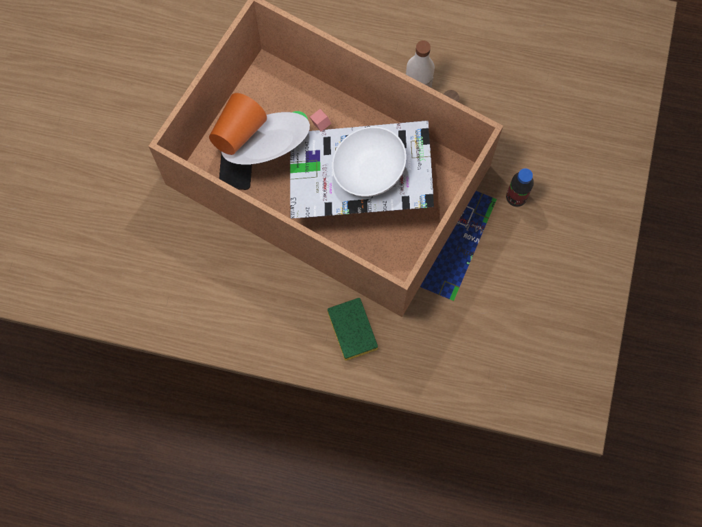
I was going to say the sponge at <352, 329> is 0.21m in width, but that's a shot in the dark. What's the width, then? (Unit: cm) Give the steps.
Depth ~ 235.6 cm
Endpoints: (336, 334), (369, 323)
Apparent size = sqrt((369 - 336)**2 + (334 - 323)**2) = 35 px
Focal length ~ 1120 px
Physical size = depth * apparent size / focal length = 235.6 * 35 / 1120 = 7.4 cm
